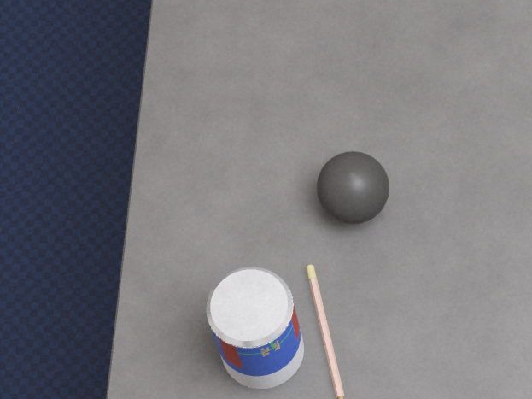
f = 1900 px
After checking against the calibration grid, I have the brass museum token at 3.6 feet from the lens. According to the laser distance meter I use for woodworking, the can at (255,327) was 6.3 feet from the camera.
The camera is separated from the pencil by 6.7 feet.
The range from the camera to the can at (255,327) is 6.3 feet.
